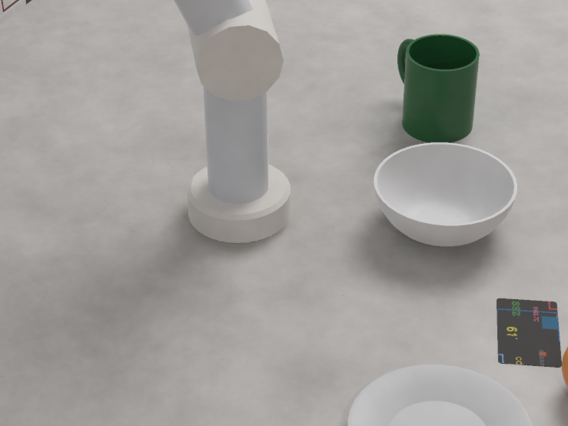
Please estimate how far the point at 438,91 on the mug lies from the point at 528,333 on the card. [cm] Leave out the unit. 31.1
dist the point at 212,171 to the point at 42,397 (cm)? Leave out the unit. 28.1
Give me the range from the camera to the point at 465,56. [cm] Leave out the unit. 144.9
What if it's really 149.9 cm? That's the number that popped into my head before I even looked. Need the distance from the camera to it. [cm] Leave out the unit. 144.9
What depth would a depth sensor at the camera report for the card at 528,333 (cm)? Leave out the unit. 120.5
